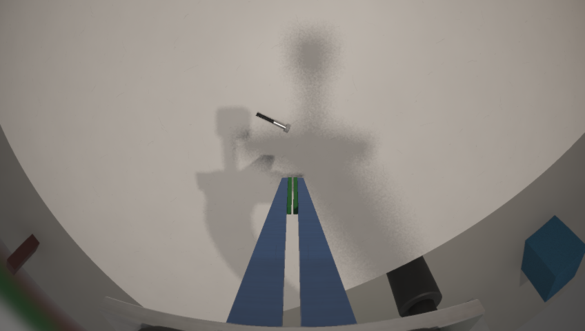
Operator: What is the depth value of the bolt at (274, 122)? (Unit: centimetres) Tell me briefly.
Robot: The camera is 25.2 cm from the bolt at (274, 122).
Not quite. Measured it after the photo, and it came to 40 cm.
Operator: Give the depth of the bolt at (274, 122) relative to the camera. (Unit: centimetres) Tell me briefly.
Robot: 40 cm.
